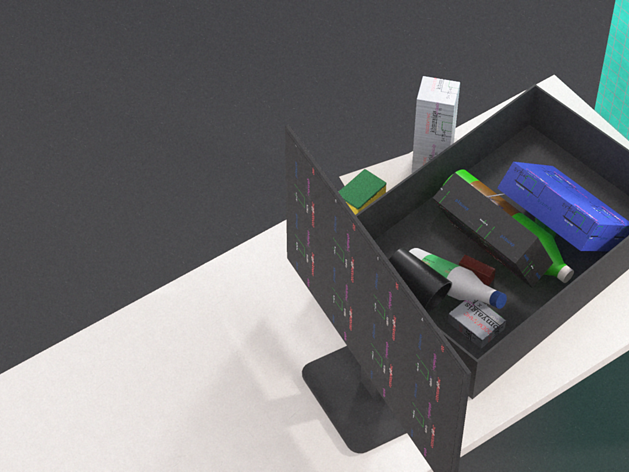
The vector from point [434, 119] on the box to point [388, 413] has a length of 0.62 metres.
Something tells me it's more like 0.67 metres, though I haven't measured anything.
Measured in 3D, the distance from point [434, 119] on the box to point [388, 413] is 0.62 metres.
